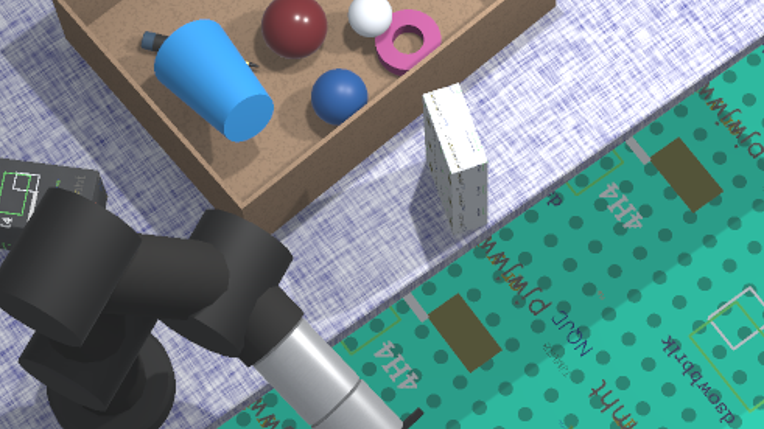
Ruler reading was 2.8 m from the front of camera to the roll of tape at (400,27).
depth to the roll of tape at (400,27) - 2.8 m
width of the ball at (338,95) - 0.05 m
